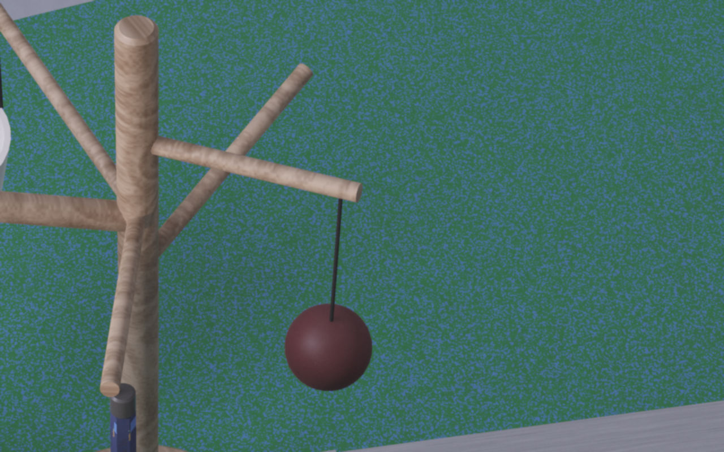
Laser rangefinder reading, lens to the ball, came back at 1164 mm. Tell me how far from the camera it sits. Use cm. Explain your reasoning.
Distance from the camera ~ 116.4 cm (from the question)
Answer: 116.4 cm
